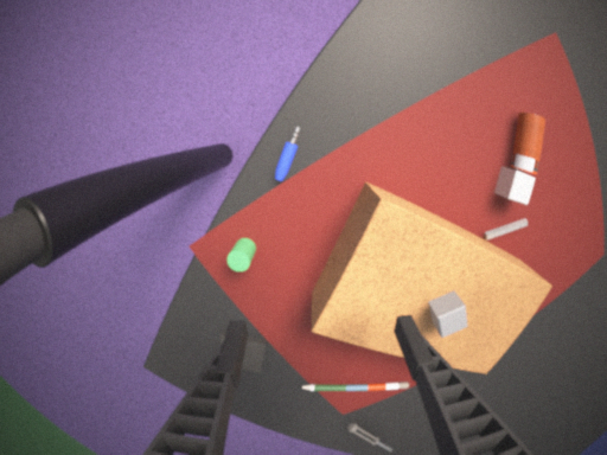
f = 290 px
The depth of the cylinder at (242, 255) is 21 cm.
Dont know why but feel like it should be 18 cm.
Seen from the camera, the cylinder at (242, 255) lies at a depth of 21 cm.
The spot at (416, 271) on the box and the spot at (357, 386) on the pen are 19 cm apart.
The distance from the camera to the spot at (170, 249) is 111 cm.
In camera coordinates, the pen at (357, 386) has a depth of 29 cm.
